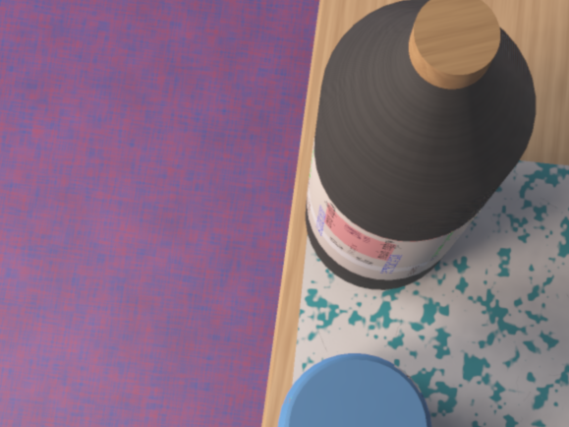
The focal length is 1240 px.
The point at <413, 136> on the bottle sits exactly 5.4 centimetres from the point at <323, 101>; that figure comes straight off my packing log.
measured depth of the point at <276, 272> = 146 centimetres.
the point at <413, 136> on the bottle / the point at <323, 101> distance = 5.4 centimetres.
